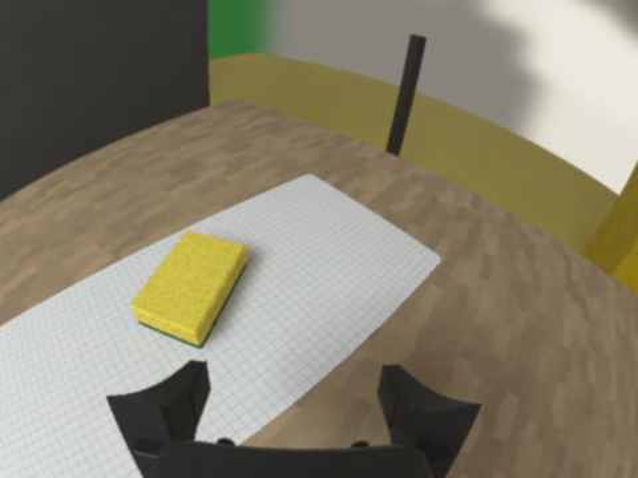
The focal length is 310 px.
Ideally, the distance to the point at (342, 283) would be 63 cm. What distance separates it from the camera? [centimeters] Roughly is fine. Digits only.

29

